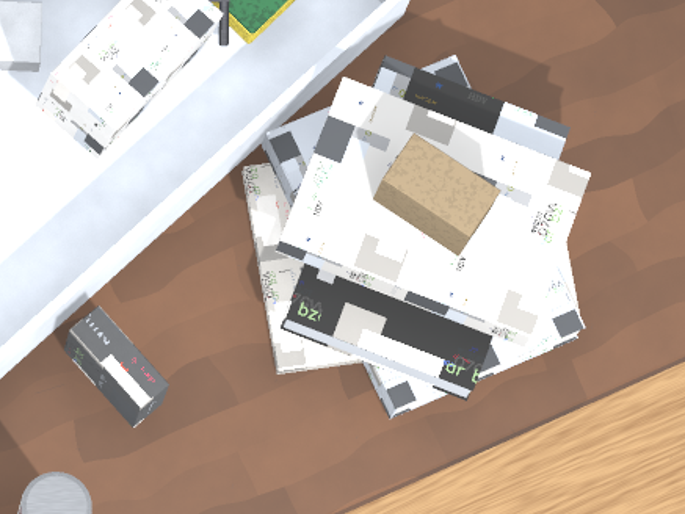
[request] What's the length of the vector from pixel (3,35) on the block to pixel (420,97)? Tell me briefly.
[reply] Close to 0.33 m.
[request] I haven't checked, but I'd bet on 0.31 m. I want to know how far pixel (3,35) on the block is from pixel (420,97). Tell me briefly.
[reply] About 0.33 m.
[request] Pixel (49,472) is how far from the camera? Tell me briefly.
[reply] Depth: 3.73 m.
